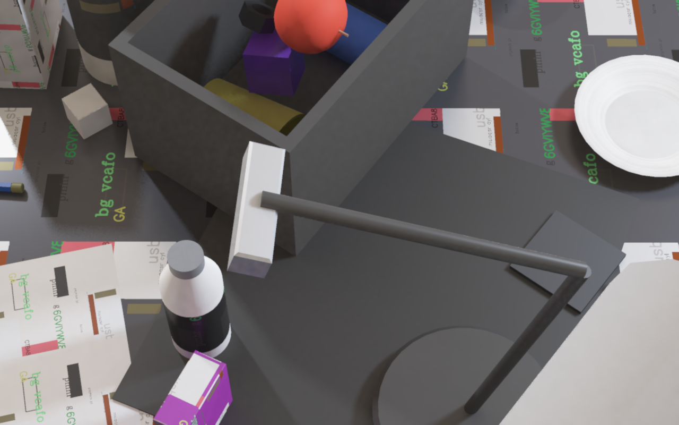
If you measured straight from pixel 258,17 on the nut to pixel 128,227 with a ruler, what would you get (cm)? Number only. 23.7
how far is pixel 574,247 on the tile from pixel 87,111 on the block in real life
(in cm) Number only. 49.3
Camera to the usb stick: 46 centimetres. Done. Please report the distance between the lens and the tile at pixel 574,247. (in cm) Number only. 118.6
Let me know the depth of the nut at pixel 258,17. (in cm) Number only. 118
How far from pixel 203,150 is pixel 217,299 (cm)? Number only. 15.5
